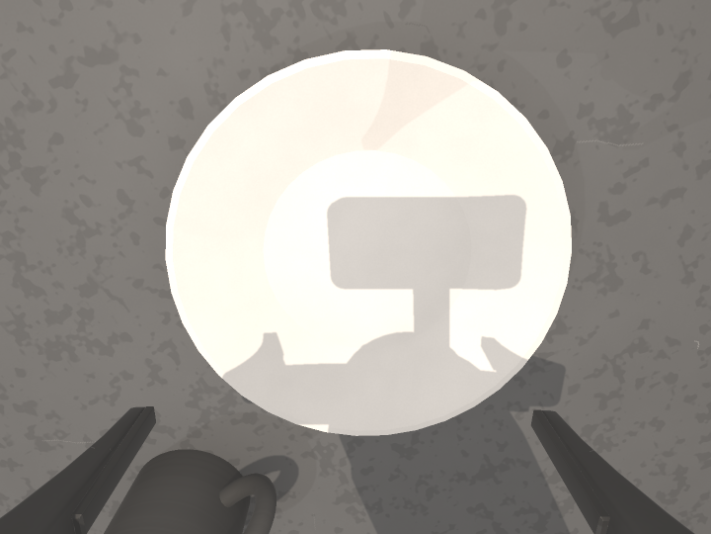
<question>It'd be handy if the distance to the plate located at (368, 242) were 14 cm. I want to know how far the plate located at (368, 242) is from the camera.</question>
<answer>20.7 cm</answer>
